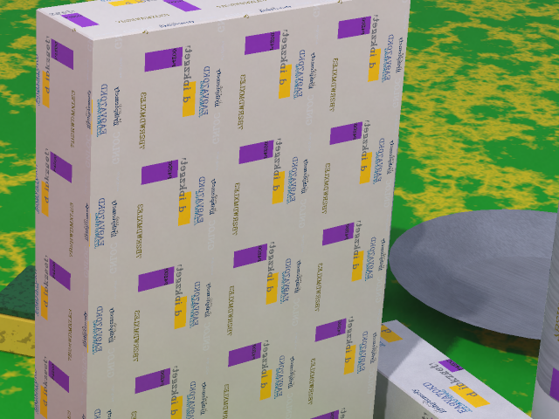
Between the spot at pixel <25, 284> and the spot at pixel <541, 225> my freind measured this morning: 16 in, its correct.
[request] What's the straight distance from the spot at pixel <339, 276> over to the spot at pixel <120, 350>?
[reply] about 5.6 in
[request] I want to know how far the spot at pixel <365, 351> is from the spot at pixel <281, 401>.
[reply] about 2.4 in
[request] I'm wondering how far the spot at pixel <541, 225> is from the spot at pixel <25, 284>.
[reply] 16 in
